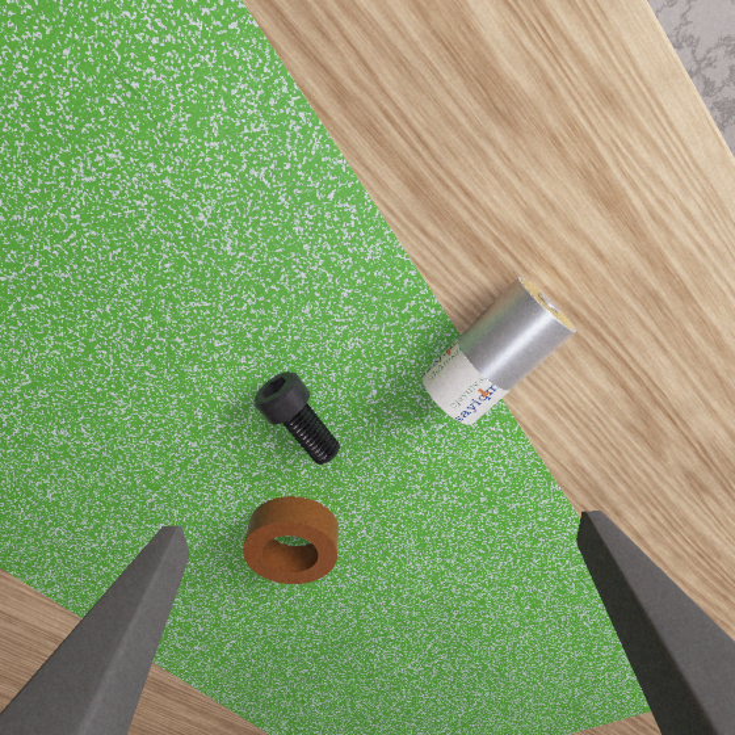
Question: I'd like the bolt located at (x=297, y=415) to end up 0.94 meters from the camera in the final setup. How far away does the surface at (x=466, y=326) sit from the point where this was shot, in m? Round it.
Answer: 0.24 meters from the camera.

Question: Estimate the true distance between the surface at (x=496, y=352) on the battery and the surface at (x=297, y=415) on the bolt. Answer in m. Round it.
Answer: approx 0.1 meters

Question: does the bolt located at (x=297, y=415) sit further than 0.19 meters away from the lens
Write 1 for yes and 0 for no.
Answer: 1

